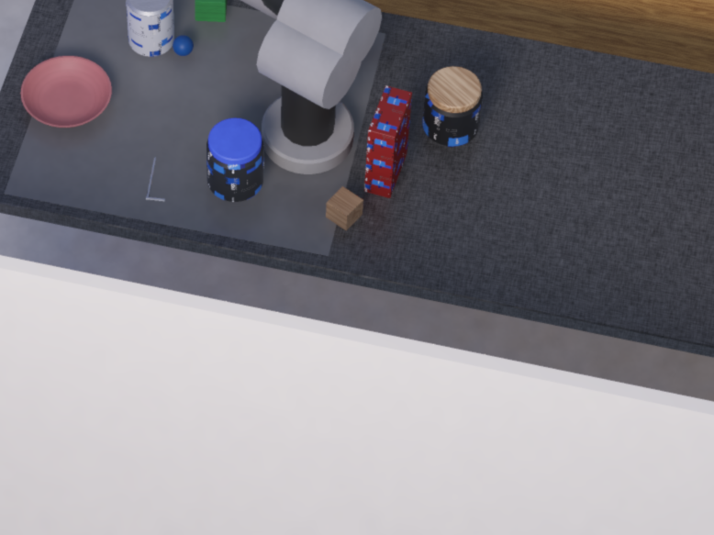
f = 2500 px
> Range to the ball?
13 ft
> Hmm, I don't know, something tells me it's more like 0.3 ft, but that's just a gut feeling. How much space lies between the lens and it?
13 ft
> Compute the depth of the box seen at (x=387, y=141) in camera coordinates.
12.2 ft
